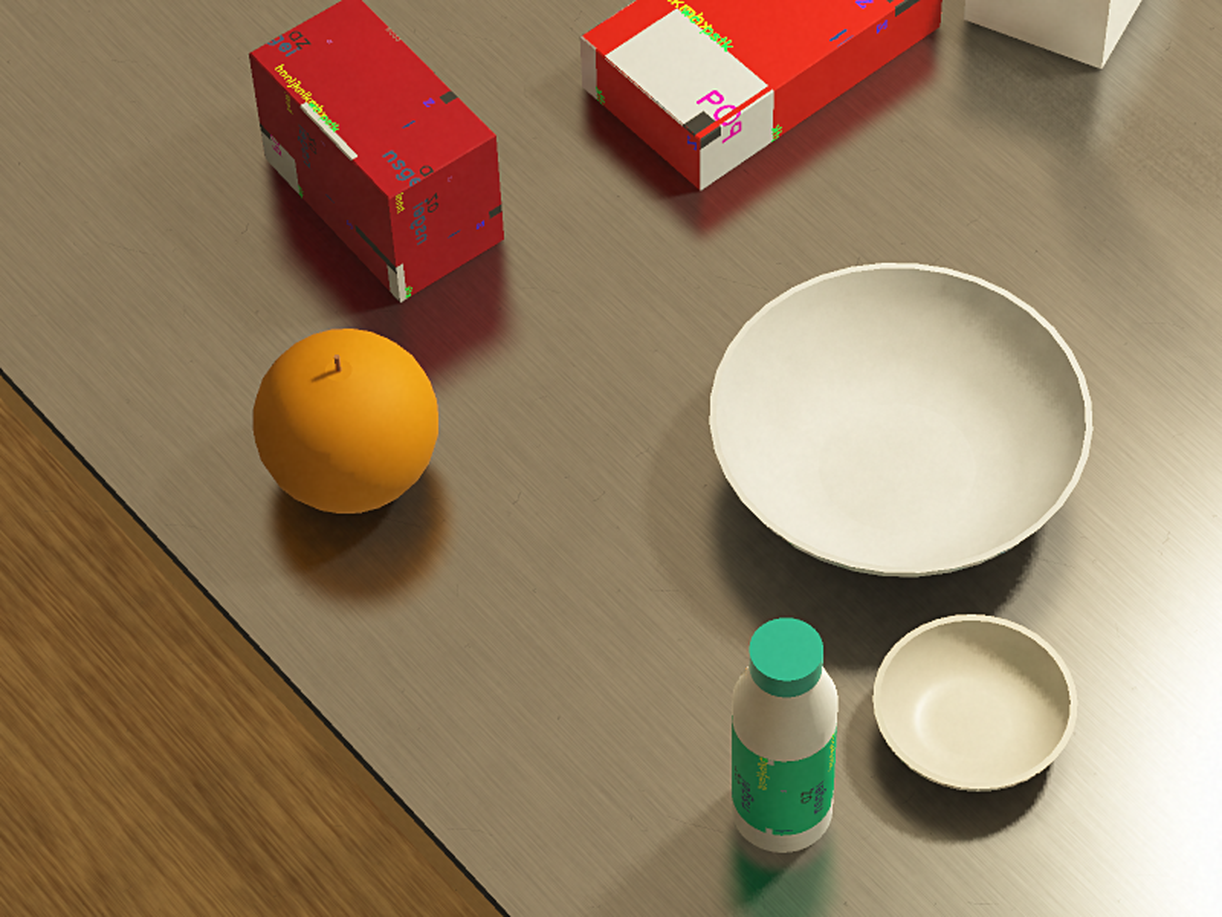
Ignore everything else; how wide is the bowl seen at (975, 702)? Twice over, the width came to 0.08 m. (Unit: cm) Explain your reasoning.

Actual size = 8.0 cm (given)
There's nothing to calculate: the width is 8.0 cm.
